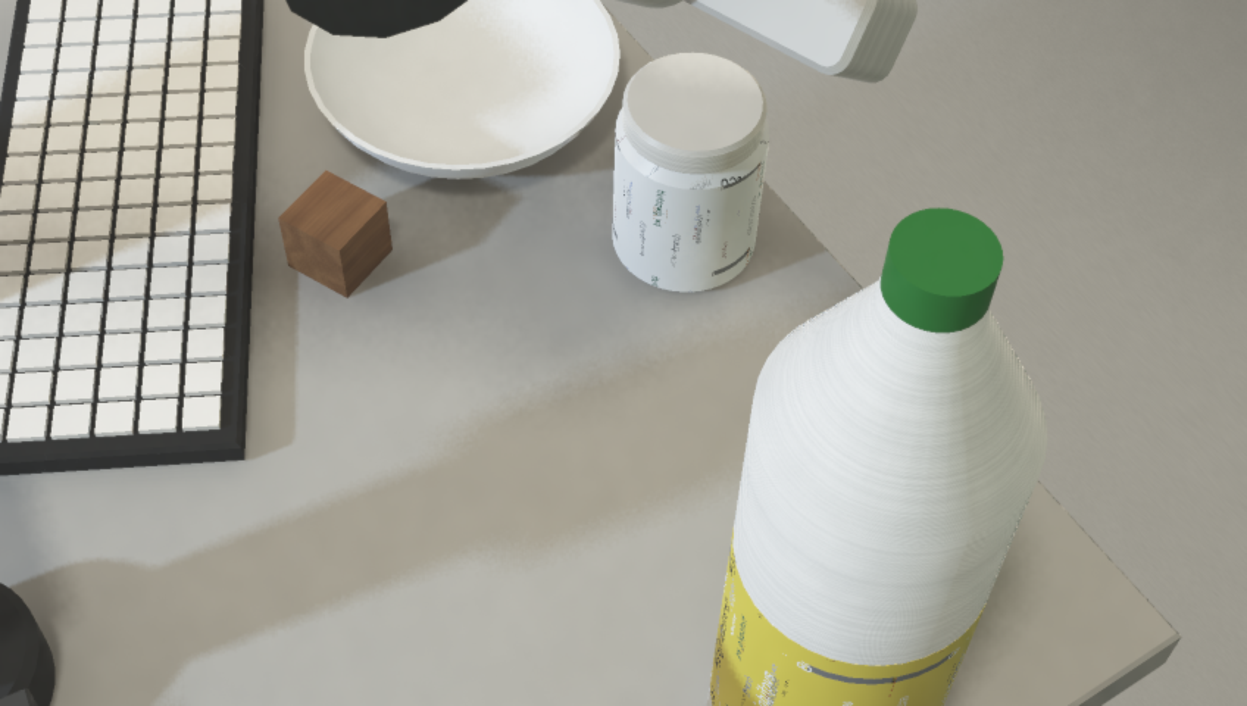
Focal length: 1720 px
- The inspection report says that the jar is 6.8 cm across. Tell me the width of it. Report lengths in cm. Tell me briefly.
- In reality, the jar is 6.8cm wide.
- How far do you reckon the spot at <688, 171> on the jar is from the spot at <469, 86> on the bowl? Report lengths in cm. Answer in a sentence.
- A string stretched from the spot at <688, 171> on the jar to the spot at <469, 86> on the bowl would measure 19.3cm.
